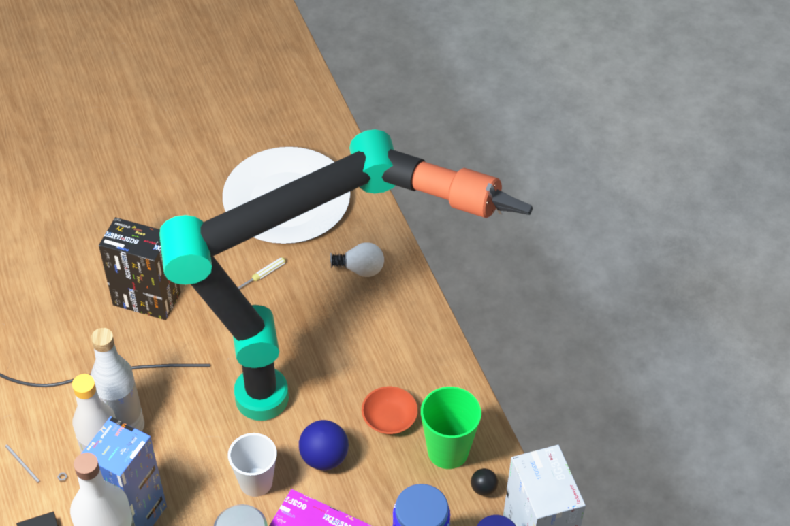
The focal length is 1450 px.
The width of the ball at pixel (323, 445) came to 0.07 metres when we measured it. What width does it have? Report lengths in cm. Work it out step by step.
True size ≈ 7.0 cm (as stated)
So the width is 7.0 cm.
